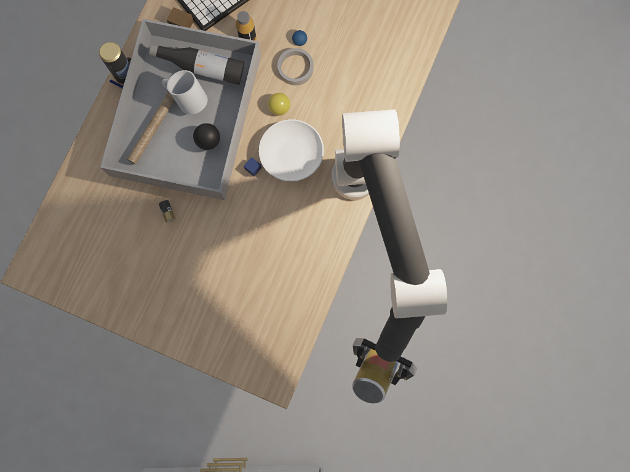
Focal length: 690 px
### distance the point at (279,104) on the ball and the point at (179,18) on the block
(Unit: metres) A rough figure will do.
0.4 m

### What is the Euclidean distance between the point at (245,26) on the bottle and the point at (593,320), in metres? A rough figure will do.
1.7 m

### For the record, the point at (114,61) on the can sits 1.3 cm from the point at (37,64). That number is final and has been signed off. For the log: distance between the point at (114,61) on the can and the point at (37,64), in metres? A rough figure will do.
That 1.3 cm doesn't fit this picture. I'd estimate 1.3 m.

